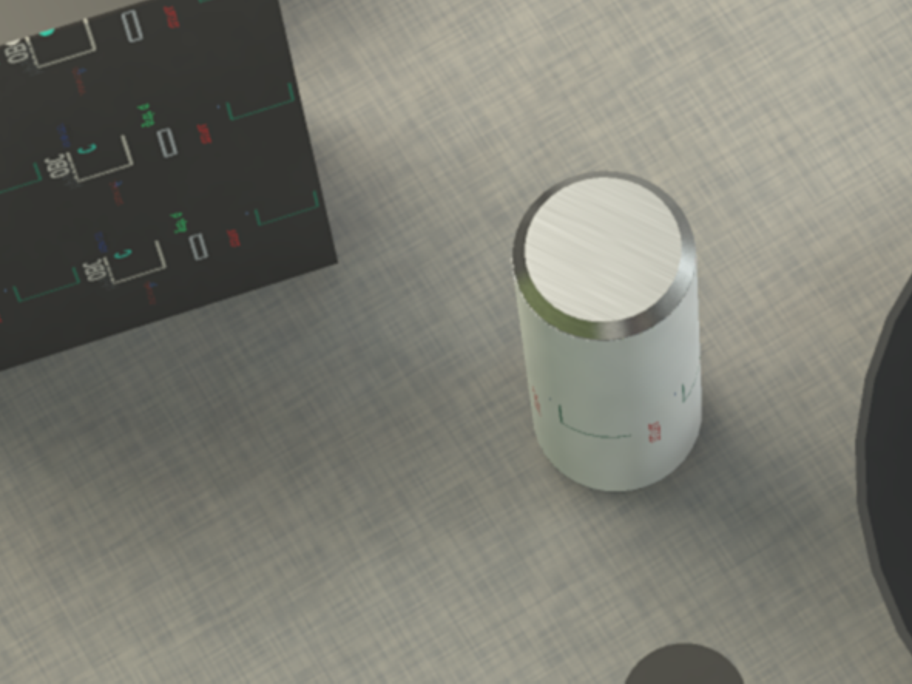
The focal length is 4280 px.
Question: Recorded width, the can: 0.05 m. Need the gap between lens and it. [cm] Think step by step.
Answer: Real span ~ 5.0 cm (given)
Edge pixels: (523, 334), (698, 328)
Apparent span = sqrt((698 - 523)**2 + (334 - 328)**2) = 175 px
Distance from the camera = focal length * real span / apparent span = 4280 * 5.0 / 175 = 122.3 cm
